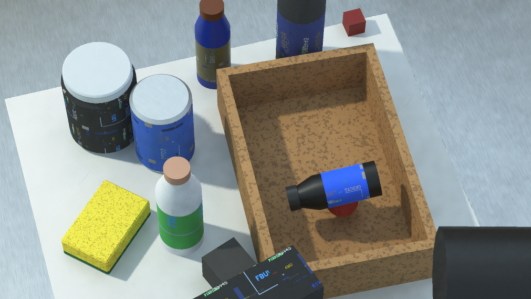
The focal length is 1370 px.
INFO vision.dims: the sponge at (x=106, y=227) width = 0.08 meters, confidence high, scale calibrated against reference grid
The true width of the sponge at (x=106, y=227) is 0.08 meters.
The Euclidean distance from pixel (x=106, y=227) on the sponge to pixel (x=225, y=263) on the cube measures 0.18 meters.
